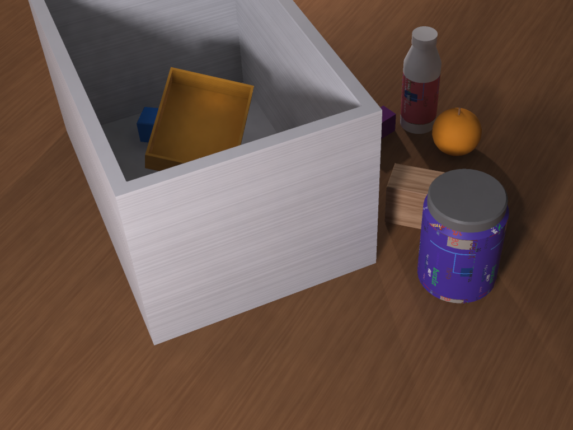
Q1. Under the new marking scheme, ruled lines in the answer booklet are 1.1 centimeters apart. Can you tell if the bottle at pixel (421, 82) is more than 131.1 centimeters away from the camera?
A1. No

